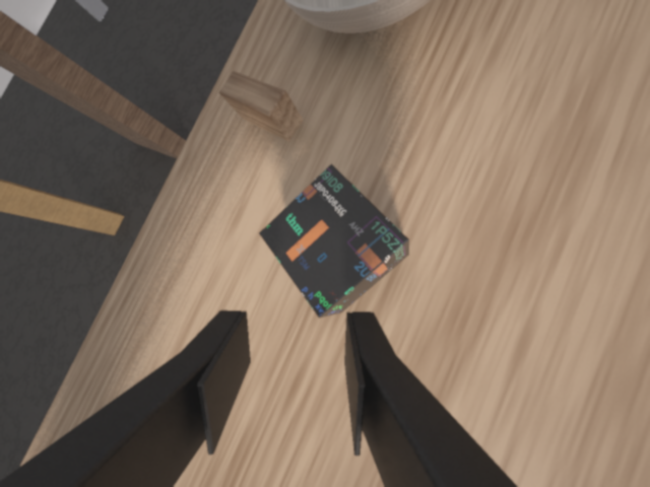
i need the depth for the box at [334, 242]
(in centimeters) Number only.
13.9
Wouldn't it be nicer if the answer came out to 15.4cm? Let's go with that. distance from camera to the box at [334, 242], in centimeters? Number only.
13.9
